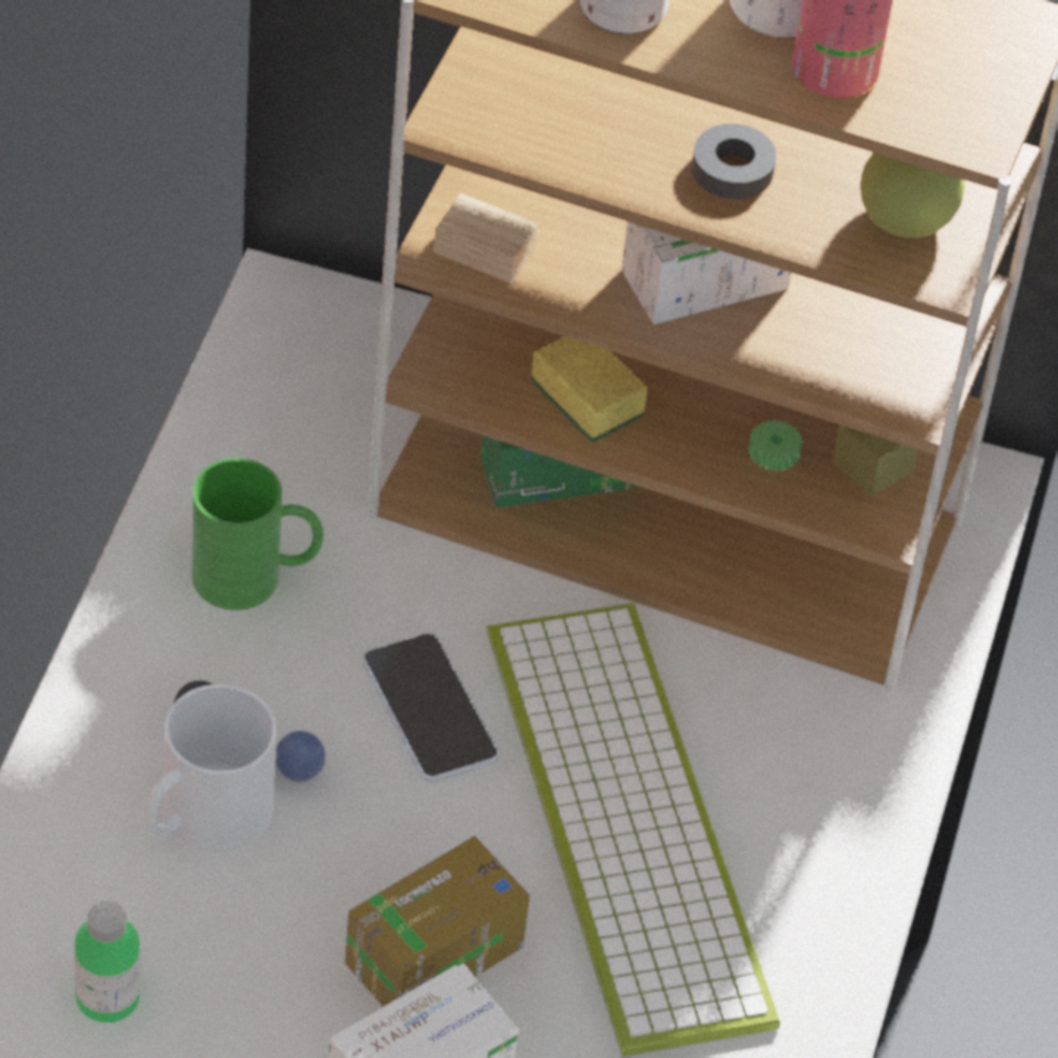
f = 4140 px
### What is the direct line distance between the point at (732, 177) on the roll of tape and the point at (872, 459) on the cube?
About 0.31 m apart.

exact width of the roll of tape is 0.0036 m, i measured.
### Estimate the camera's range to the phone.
I'd say 3.46 m.

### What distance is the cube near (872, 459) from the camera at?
It's roughly 3.4 m from the lens.

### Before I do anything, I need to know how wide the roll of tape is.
I think there's been a mix-up: it looks like 0.06 m, not 0.0036 m.

